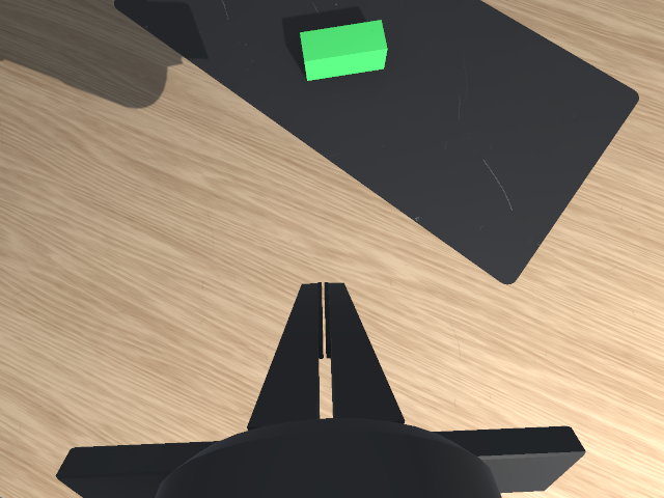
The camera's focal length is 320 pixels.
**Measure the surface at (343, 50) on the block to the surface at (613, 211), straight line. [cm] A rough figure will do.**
around 27 cm

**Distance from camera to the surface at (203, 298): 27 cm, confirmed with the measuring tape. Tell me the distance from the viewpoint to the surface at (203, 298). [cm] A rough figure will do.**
27 cm

